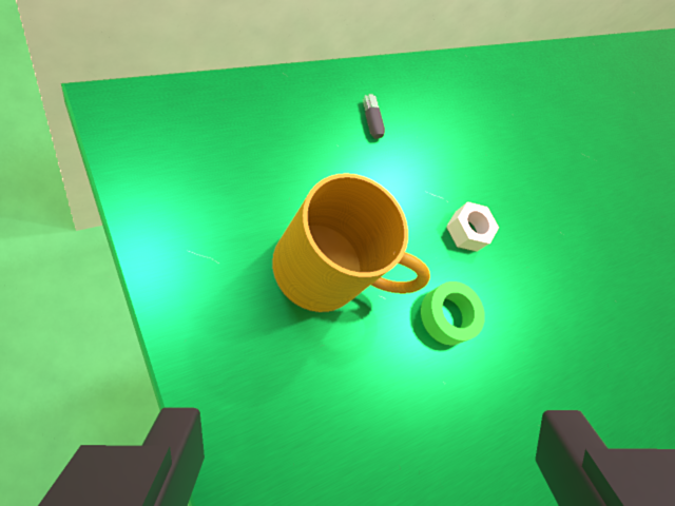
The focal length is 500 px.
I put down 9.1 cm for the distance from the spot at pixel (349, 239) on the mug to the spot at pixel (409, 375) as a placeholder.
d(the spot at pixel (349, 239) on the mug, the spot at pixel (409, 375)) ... 12.4 cm.
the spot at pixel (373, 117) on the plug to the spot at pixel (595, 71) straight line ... 37.5 cm.
